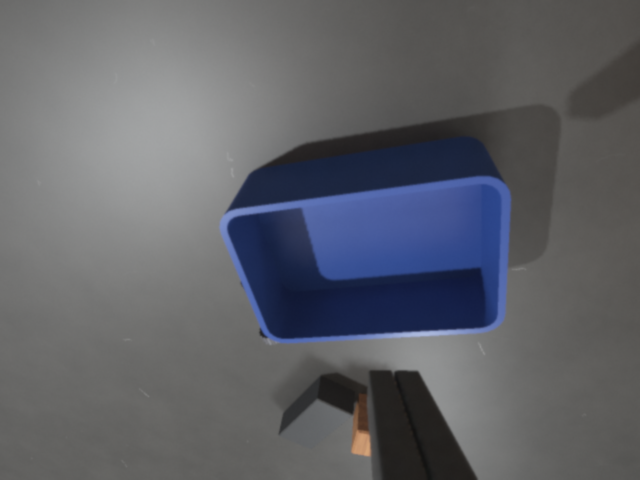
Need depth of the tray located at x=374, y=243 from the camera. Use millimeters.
roughly 230mm
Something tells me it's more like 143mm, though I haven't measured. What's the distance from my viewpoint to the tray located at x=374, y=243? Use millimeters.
roughly 230mm
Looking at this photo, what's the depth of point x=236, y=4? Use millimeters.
roughly 171mm
